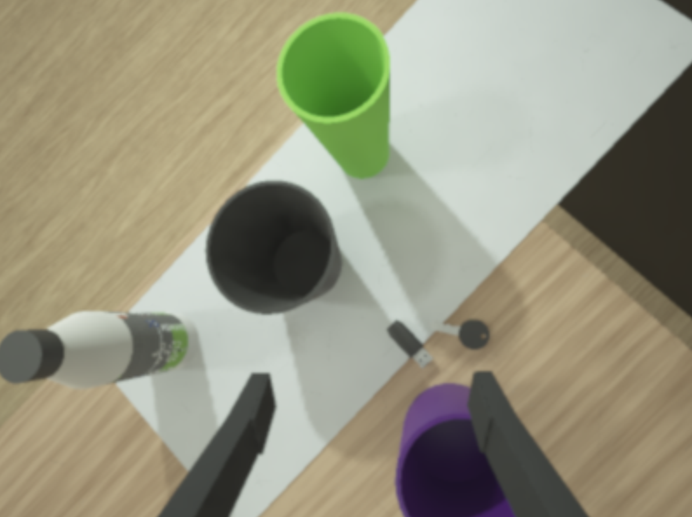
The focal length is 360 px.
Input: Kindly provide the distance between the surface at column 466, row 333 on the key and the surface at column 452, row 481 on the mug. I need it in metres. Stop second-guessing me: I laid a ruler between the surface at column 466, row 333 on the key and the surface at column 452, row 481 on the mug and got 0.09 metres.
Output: 0.09
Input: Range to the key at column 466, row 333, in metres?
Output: 0.21
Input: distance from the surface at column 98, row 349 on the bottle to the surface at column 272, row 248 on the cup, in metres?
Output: 0.11
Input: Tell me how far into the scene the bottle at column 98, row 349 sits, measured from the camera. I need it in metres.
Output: 0.18
